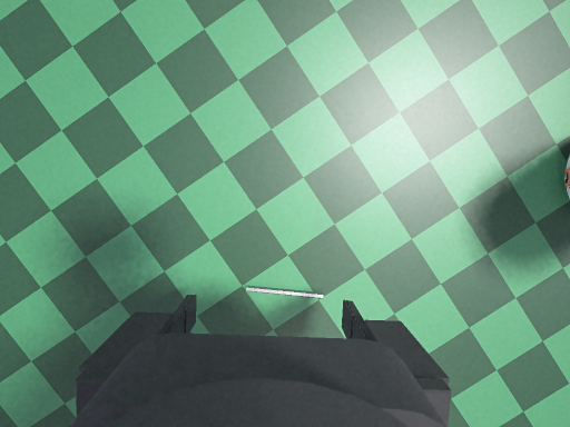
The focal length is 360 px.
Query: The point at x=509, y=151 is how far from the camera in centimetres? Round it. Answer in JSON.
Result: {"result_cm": 19}
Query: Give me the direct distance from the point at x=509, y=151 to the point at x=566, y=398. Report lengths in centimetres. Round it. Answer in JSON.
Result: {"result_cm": 14}
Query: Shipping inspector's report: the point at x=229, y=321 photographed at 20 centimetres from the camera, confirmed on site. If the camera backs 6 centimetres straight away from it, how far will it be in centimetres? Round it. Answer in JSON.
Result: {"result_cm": 26}
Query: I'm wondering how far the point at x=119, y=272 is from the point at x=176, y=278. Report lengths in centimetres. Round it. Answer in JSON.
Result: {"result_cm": 3}
